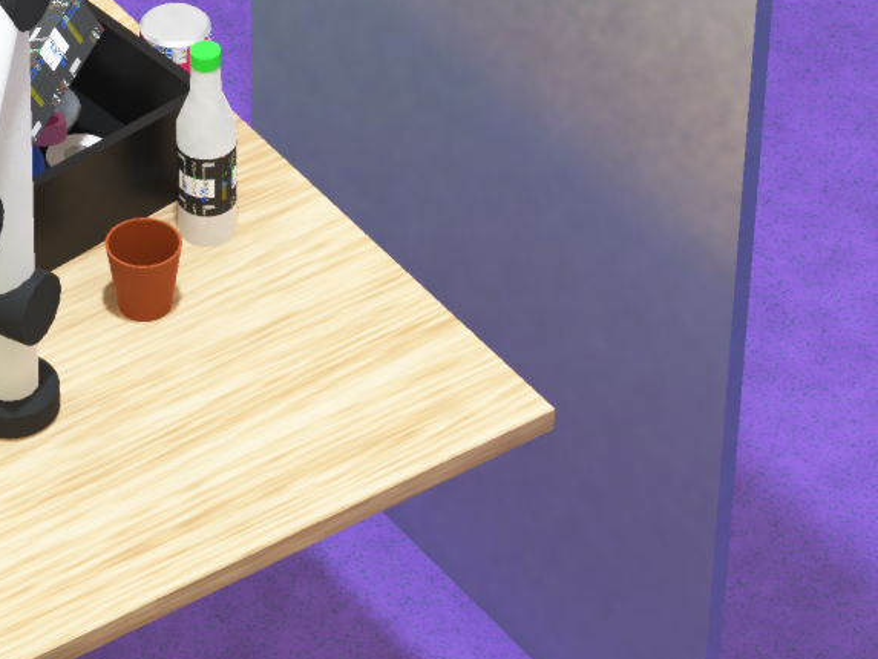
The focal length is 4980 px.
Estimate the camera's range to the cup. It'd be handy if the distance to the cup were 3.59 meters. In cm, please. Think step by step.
Actual size: about 10.3 cm
Opposite edges: (144, 218), (144, 321)
Size in pixels = 321 - 218 = 103 px
Distance from the camera = focal length * actual size / size in pixels = 4980 * 10.3 / 103 = 498.0 cm
